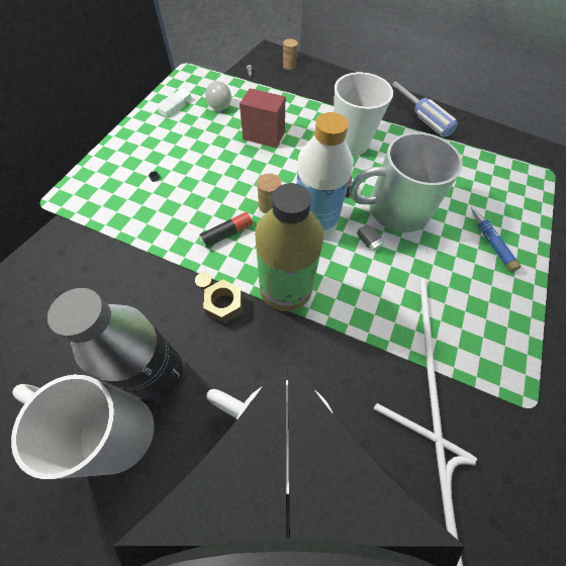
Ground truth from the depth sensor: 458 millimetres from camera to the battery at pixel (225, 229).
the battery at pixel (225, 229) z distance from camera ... 458 millimetres
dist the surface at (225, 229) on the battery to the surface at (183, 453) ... 273 millimetres
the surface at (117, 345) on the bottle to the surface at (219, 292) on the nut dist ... 186 millimetres
